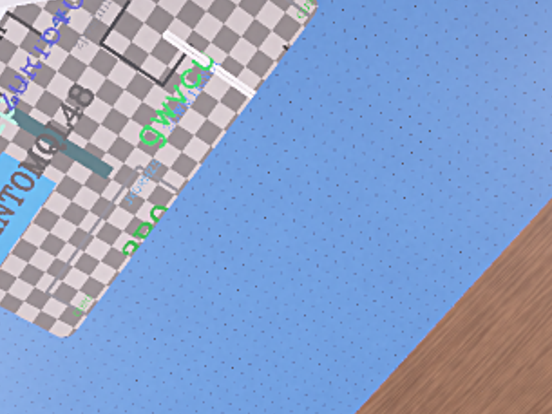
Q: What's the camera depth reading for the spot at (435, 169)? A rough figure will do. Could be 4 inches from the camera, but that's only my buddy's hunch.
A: 21 inches.
